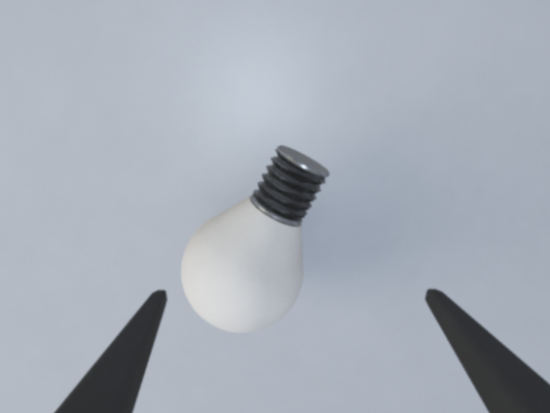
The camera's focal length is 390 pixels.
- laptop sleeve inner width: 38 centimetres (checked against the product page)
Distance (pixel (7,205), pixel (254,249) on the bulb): 13.8 centimetres
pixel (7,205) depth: 19.4 centimetres
